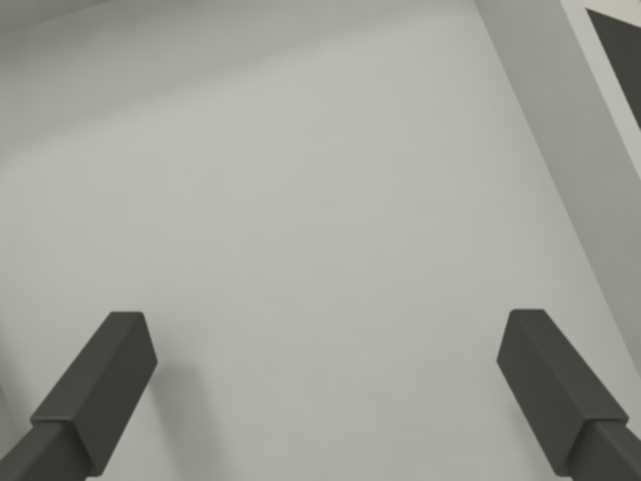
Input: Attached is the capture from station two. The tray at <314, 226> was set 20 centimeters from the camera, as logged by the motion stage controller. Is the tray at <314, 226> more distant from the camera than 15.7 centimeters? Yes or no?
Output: yes
